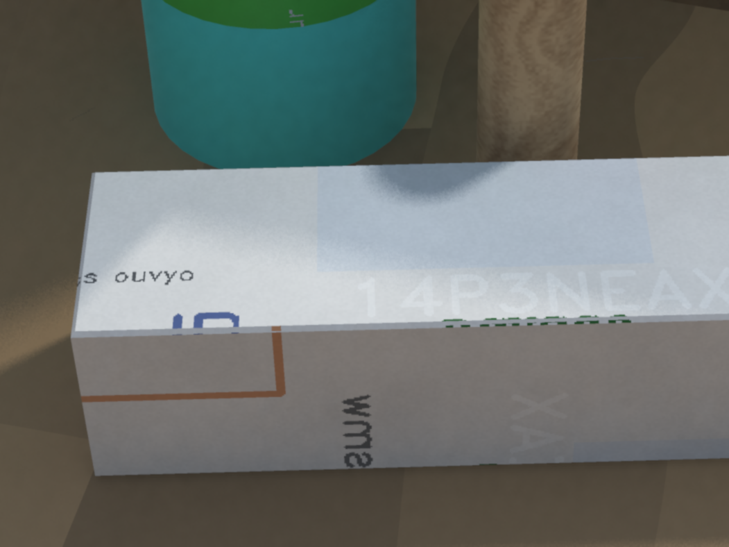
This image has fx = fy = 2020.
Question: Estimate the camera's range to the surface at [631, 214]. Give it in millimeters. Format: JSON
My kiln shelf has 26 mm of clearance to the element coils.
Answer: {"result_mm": 372}

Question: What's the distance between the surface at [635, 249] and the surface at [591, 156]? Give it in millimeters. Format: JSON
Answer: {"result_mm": 81}

